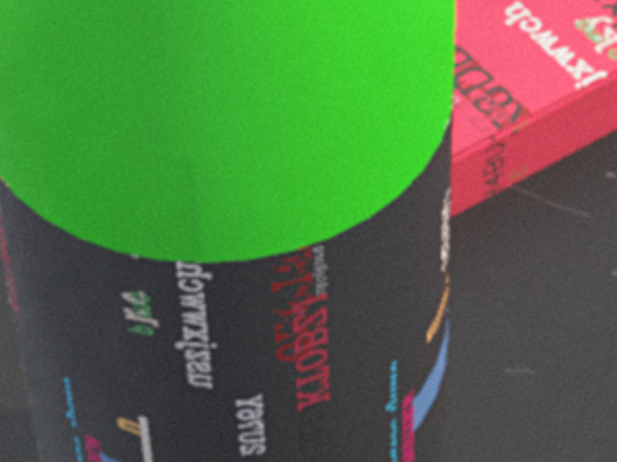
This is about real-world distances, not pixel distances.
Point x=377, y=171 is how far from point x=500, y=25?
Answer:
Roughly 18.1 cm.
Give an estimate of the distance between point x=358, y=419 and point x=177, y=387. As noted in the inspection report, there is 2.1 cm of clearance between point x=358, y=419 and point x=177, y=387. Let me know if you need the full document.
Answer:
2.1 cm.
